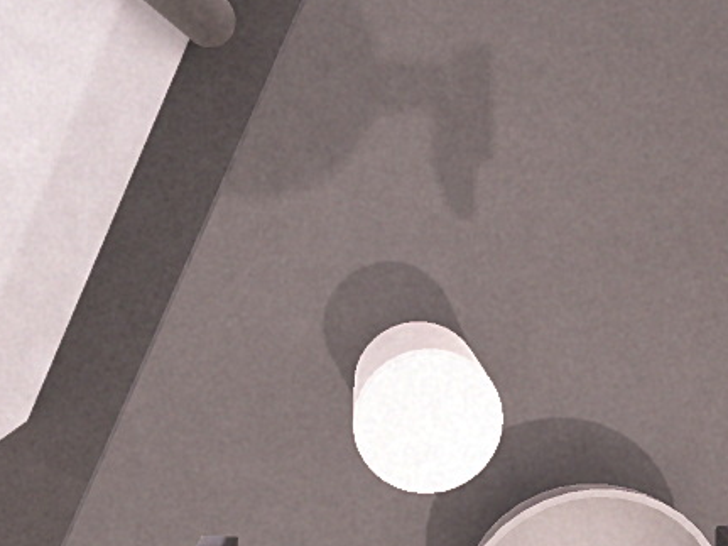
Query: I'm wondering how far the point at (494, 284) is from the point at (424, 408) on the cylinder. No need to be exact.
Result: approximately 6cm
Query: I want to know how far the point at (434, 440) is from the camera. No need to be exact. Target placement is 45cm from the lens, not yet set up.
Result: approximately 20cm
